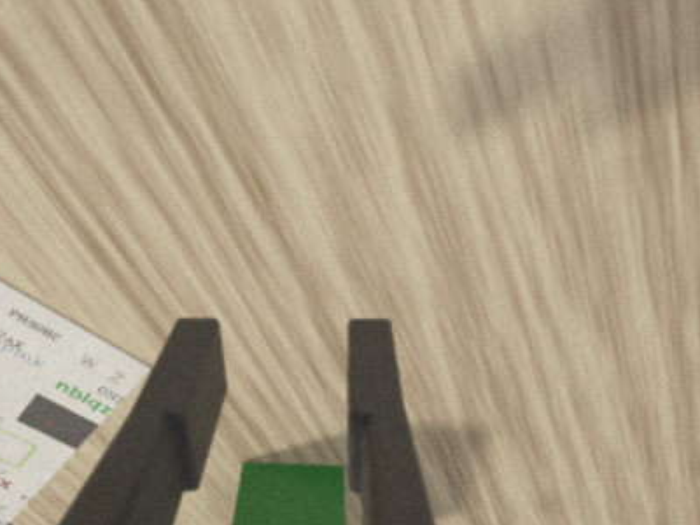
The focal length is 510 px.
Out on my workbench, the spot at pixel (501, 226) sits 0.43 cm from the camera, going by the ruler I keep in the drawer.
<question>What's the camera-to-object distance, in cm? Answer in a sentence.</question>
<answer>0.43 cm can't be right. It looks like about 15.2 cm.</answer>
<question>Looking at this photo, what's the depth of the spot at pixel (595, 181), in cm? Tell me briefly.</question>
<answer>About 14.6 cm.</answer>
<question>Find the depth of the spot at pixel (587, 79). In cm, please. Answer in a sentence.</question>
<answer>It's roughly 13.2 cm from the lens.</answer>
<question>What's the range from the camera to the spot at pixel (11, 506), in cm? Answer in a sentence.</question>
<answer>That's 20.5 cm.</answer>
